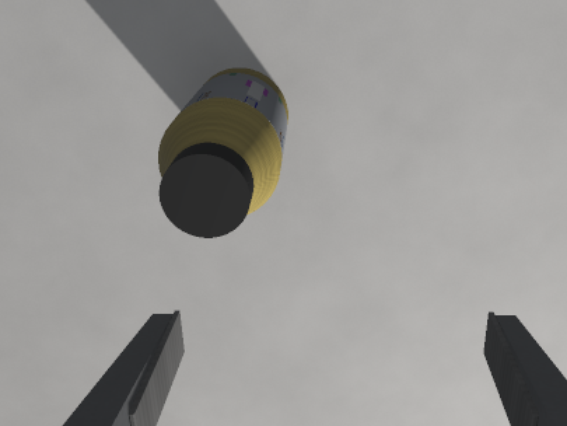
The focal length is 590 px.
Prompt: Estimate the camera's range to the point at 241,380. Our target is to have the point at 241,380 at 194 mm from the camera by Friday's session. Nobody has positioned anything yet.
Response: 369 mm.

